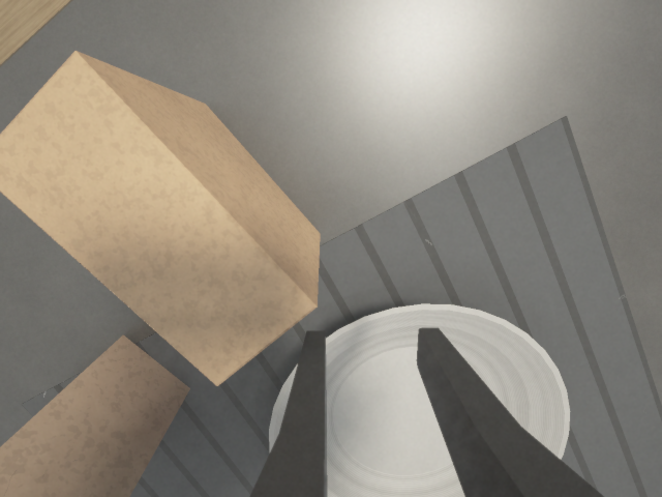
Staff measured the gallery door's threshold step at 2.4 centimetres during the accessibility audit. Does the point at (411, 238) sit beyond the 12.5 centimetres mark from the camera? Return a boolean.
True
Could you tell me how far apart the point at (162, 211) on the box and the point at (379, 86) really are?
12.1 centimetres
